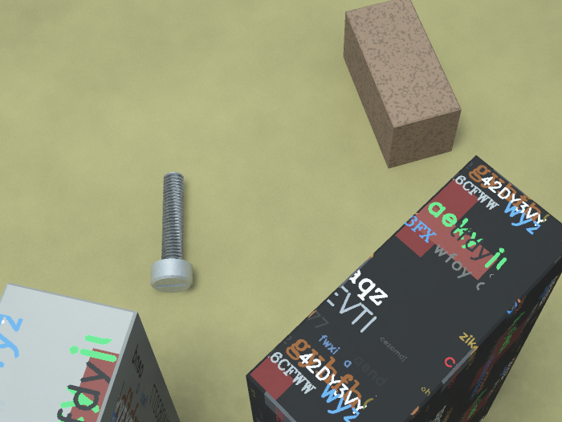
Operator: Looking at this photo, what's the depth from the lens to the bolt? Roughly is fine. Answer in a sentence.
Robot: The bolt has a depth from the camera of 0.46m.
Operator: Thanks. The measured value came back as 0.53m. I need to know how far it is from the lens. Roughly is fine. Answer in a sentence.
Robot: The bolt sits 0.53m from the camera.
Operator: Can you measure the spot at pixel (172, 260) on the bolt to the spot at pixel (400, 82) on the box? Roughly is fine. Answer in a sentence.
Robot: The direct distance between the spot at pixel (172, 260) on the bolt and the spot at pixel (400, 82) on the box works out to 0.16m.
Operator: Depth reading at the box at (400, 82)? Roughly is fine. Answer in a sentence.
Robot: The box at (400, 82) is at a depth of 0.56m.
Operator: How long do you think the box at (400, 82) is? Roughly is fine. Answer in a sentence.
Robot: The overall length of the box at (400, 82) works out to 0.09m.
